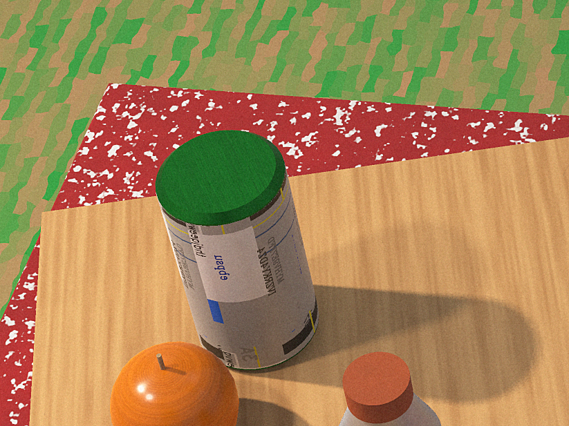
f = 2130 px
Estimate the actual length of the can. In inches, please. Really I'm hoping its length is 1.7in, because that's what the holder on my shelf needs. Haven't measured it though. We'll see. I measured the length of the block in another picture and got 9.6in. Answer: About 5.2in.
